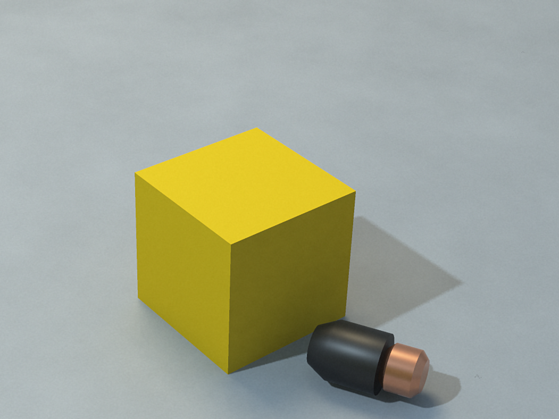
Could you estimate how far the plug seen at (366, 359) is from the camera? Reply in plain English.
Approximately 41.9 centimeters.
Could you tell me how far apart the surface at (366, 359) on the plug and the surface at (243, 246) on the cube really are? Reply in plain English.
They're about 5.5 centimeters apart.
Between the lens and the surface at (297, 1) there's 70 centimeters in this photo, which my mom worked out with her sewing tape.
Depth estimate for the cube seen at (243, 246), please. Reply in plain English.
That's 41.3 centimeters.
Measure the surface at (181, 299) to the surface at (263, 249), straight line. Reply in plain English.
4.3 centimeters
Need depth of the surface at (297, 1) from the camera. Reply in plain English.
That's 70 centimeters.
